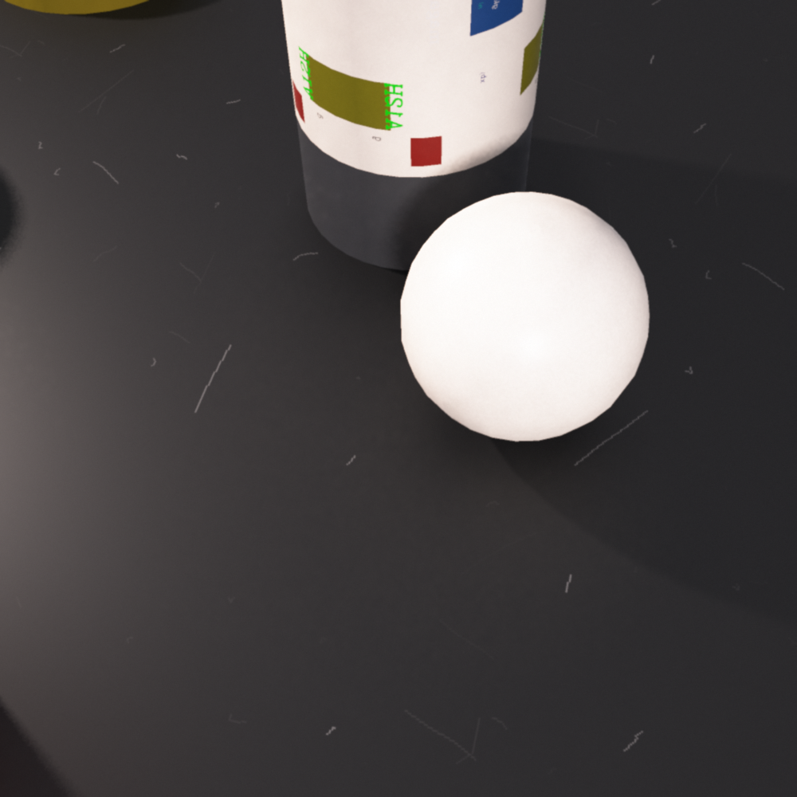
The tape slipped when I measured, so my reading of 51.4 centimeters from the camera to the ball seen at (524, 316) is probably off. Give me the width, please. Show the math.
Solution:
Depth ≈ 26.6 cm
Opposite edges: (413, 372), (635, 261)
Size in pixels = √((635 − 413)² + (372 − 261)²) = 248 px
Focal length ≈ 1020 px
Real size = depth × size in pixels ÷ focal length = 26.6 × 248 ÷ 1020 = 6.5 cm
